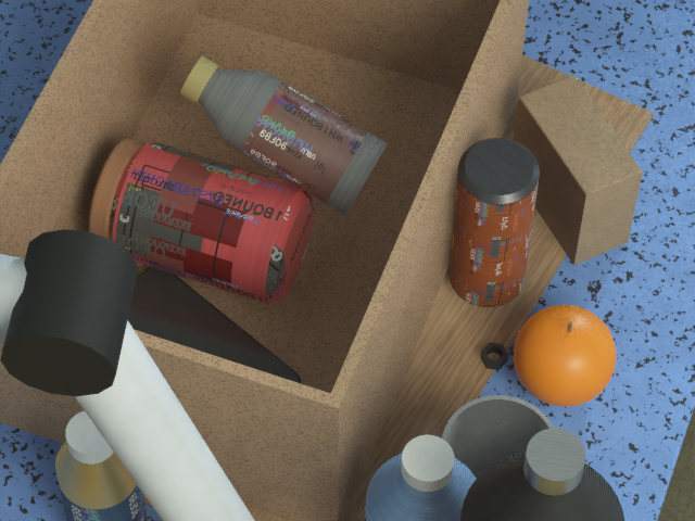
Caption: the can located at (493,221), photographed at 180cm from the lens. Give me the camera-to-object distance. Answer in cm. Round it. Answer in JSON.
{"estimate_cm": 180}
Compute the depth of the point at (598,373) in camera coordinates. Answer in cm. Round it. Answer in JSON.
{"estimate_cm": 181}
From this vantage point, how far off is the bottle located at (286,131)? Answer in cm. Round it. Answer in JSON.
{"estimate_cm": 183}
